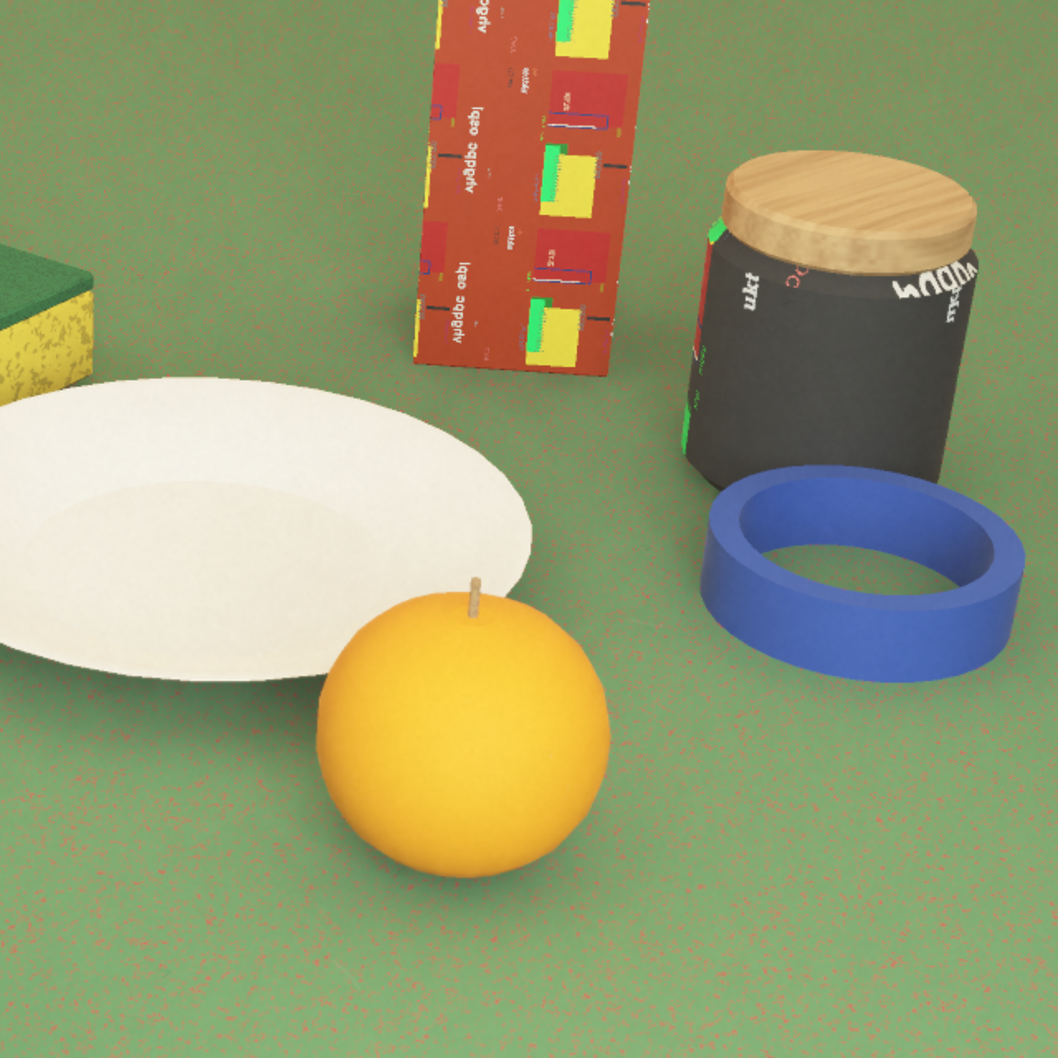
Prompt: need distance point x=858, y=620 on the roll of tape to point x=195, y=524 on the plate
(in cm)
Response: about 20.6 centimeters

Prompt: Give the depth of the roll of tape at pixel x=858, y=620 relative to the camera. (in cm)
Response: about 69.7 centimeters

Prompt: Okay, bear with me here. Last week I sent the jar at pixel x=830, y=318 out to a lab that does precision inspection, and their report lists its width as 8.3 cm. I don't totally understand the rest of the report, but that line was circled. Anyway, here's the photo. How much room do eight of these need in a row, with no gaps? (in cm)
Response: 66.4 centimeters

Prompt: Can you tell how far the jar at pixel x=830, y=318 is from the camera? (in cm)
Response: about 75.4 centimeters

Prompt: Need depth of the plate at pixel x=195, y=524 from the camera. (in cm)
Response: about 76.6 centimeters

